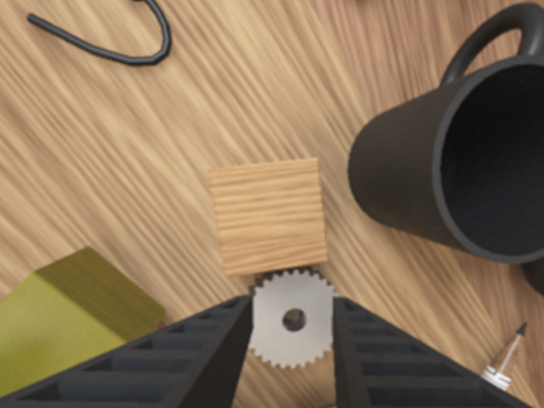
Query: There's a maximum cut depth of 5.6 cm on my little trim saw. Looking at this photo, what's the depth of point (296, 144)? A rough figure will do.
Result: The distance between the lens and point (296, 144) is 20 cm.
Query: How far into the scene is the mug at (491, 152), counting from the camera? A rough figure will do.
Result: The depth of the mug at (491, 152) is 17 cm.
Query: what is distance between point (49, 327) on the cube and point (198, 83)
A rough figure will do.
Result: Going straight from point (49, 327) on the cube to point (198, 83) covers 13 cm.
